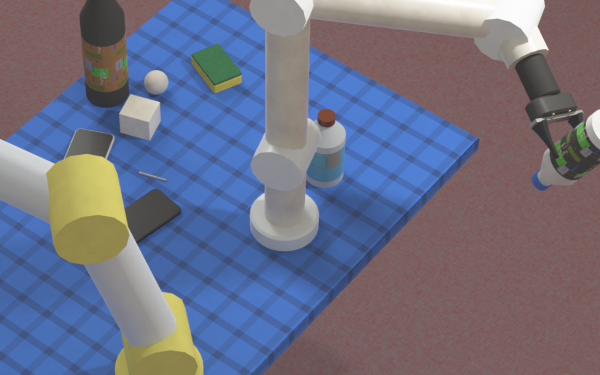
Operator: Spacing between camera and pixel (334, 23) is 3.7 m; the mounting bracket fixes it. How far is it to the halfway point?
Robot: 1.85 m.
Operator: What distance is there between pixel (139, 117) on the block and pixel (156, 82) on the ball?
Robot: 0.08 m.
